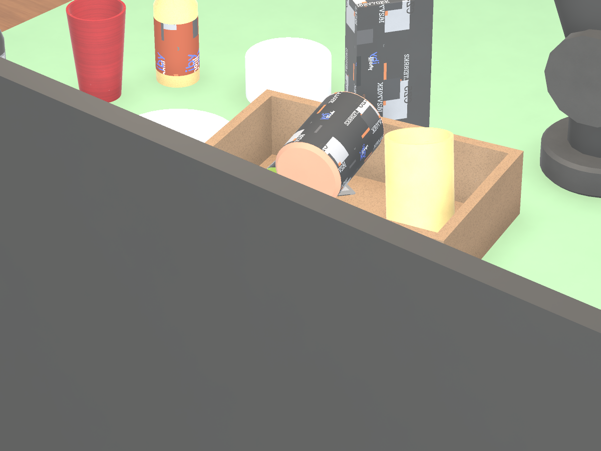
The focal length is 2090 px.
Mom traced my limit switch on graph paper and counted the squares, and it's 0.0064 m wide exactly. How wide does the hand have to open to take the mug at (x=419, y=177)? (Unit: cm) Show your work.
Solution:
Depth ≈ 207.9 cm
Edge pixels: (385, 180), (453, 179)
Span in the image = √((453 - 385)² + (180 - 179)²) = 68 px
Physical span = depth × span in the image / focal length = 207.9 × 68 / 2090 = 6.8 cm
